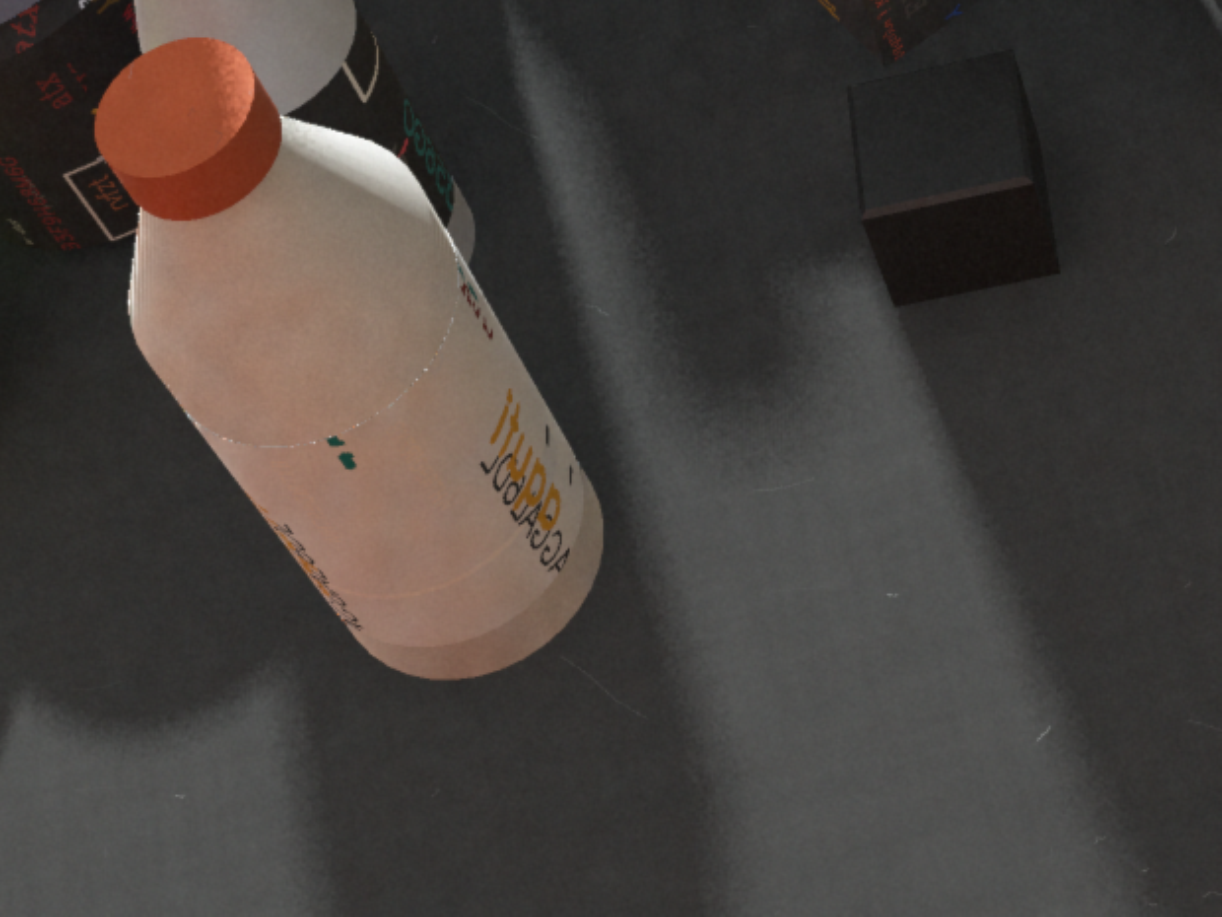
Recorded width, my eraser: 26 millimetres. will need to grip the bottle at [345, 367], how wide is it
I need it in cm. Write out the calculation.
Depth: about 57.0 cm
Opposite edges: (202, 434), (471, 274)
Apparent span = sqrt((471 - 202)^2 + (434 - 274)^2) = 313 px
Focal length: about 3050 px
Real span = depth * apparent span / focal length = 57.0 * 313 / 3050 = 5.8 cm
